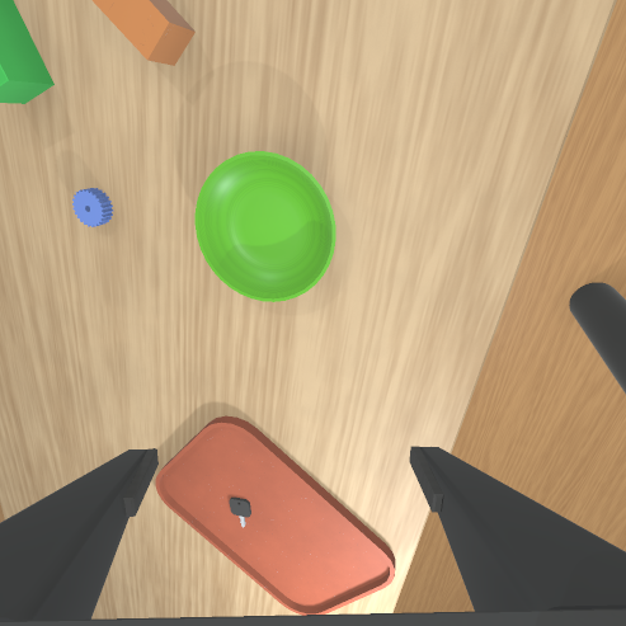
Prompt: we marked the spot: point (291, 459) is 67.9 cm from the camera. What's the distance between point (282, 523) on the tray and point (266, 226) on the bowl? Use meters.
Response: The vector from point (282, 523) on the tray to point (266, 226) on the bowl has a length of 0.503 meters.

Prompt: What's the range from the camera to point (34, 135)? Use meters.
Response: The range from the camera to point (34, 135) is 0.579 meters.

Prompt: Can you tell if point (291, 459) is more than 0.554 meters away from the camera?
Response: Yes

